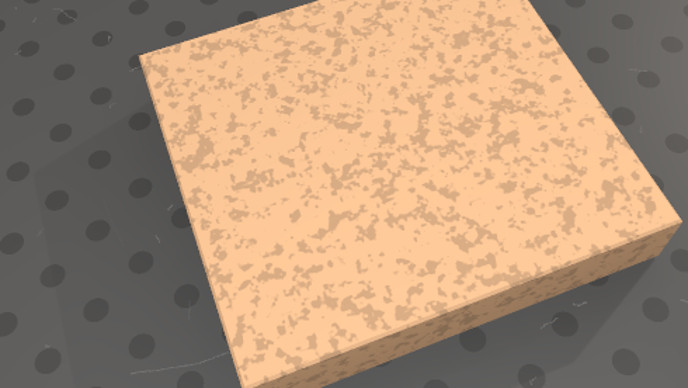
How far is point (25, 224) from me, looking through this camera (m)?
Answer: Approx. 0.237 m.
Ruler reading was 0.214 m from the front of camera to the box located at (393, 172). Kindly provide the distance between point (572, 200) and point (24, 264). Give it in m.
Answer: Approx. 0.163 m.
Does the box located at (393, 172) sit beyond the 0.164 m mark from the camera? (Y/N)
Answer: Y.
